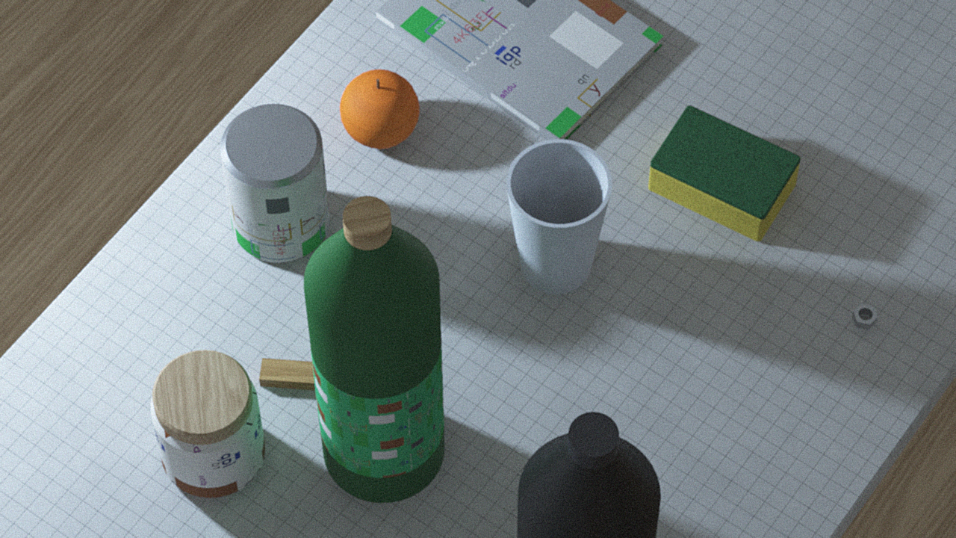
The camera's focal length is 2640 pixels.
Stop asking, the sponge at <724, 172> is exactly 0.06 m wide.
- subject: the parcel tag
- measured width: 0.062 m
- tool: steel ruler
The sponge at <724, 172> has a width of 0.06 m.
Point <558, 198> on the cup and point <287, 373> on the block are 0.2 m apart.
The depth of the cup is 1.63 m.
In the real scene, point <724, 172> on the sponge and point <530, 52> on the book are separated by 0.16 m, point to point.
